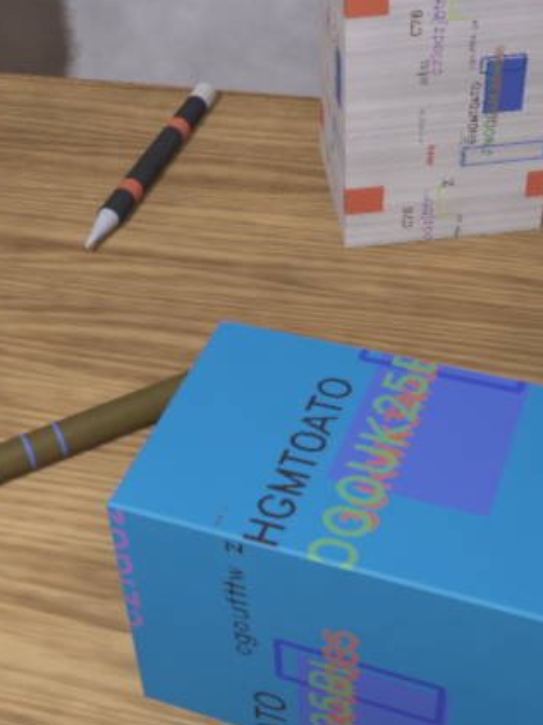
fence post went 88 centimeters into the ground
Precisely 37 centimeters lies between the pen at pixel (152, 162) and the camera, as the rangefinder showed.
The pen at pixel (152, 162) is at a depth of 37 centimeters.
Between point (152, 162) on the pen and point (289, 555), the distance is 21 centimeters.
